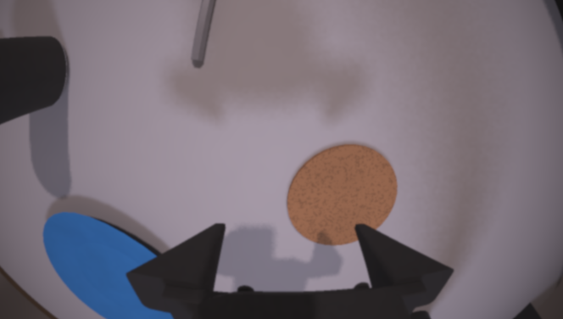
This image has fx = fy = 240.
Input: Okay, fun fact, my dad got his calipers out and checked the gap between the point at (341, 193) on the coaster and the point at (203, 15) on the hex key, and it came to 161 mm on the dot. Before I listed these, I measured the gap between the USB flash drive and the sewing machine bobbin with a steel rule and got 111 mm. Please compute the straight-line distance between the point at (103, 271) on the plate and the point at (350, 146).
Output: 313 mm
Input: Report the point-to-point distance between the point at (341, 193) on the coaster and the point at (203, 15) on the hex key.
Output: 161 mm
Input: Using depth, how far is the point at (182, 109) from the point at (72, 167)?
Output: 138 mm
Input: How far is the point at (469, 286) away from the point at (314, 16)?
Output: 432 mm
